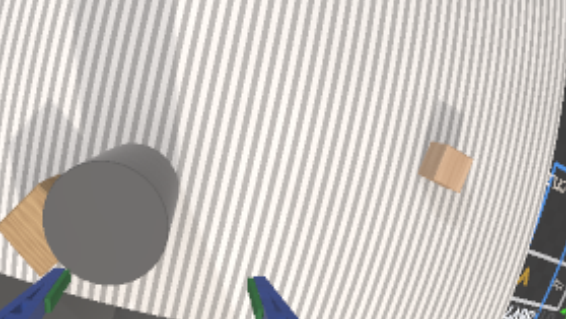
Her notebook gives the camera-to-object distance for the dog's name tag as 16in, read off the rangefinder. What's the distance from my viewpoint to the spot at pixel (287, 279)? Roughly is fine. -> 11in.
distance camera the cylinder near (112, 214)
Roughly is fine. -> 7in.
